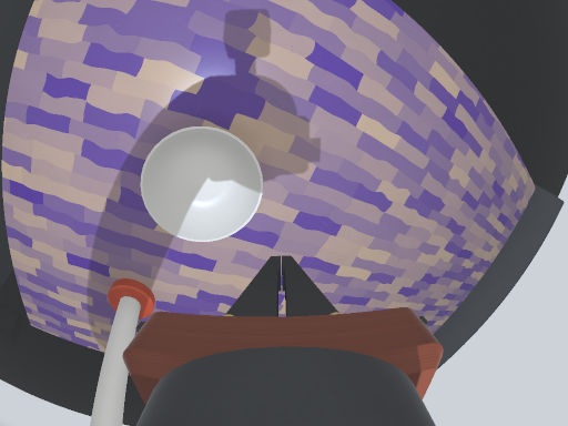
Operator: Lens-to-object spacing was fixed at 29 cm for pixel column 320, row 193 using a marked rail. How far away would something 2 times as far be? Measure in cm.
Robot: Going by the figure you gave, it's 58 cm.
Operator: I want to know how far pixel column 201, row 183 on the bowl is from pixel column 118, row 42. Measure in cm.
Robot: 16.7 cm
